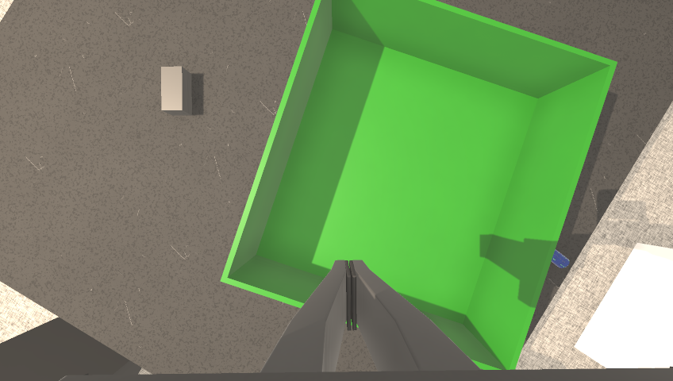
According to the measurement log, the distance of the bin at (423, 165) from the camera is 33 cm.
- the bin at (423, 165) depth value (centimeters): 33
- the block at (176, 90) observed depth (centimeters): 31.1
